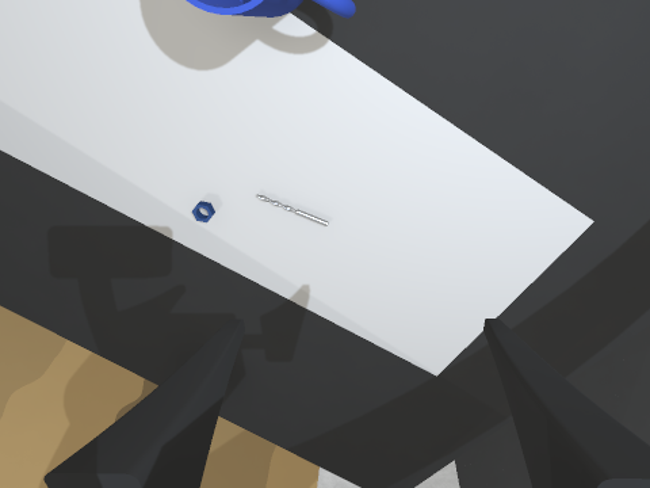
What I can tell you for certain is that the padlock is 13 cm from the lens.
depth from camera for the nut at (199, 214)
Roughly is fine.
38 cm
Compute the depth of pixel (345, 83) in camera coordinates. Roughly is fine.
31 cm
